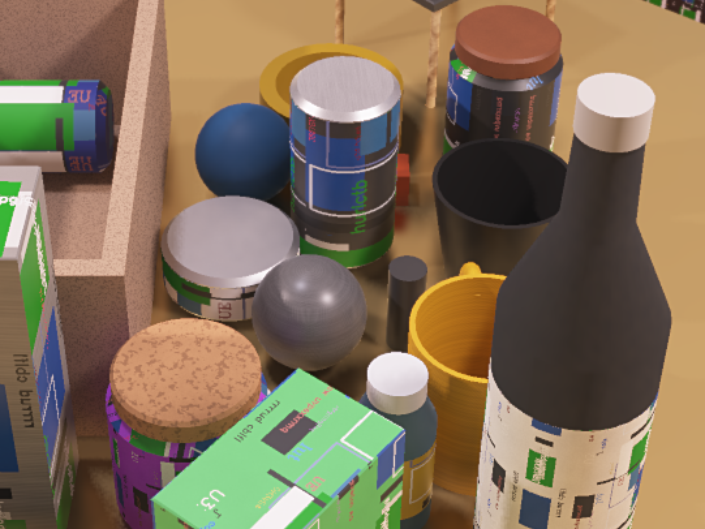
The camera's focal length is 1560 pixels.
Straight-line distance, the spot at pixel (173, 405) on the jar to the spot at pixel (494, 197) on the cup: 295 mm.
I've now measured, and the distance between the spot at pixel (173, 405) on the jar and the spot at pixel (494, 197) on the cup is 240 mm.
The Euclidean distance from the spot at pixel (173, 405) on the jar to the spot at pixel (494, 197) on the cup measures 240 mm.
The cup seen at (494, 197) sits 790 mm from the camera.
